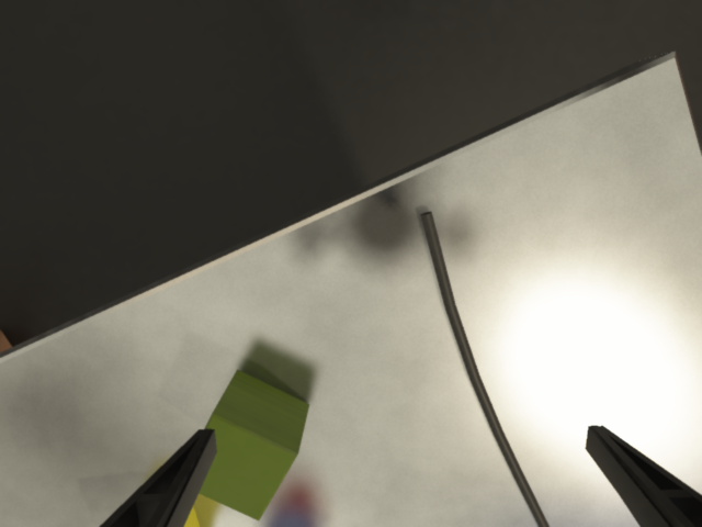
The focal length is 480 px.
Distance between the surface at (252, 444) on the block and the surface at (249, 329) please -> I'd say 2 inches.
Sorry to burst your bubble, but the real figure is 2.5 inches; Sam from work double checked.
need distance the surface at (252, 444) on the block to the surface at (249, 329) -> That's given as 2.5 inches.
